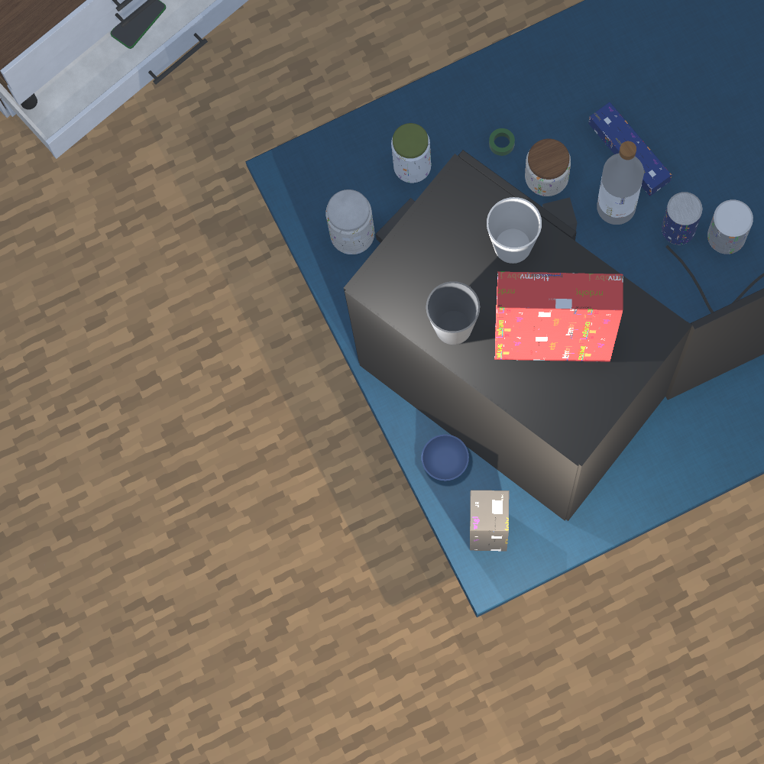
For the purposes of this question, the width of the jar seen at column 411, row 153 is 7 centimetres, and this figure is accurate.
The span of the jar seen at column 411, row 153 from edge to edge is 7 centimetres.
